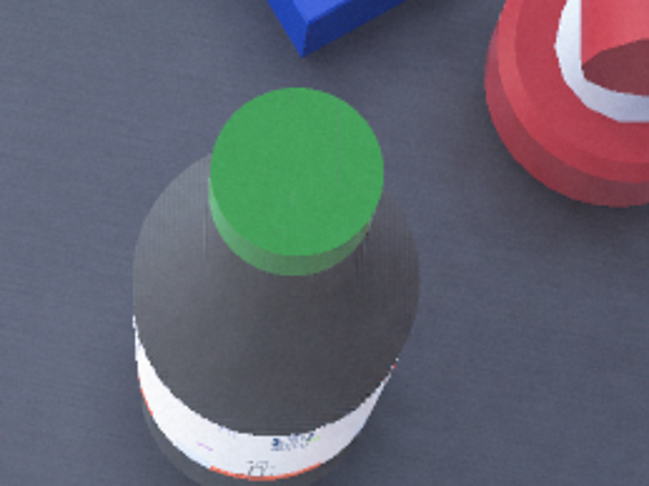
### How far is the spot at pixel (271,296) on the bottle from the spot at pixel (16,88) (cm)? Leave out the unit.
22.4

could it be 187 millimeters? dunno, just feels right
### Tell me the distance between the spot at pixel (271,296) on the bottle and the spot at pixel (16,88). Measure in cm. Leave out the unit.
22.4

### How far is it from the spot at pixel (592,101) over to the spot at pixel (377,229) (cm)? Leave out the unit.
15.5

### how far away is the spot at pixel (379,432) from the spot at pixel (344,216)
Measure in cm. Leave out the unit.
23.2

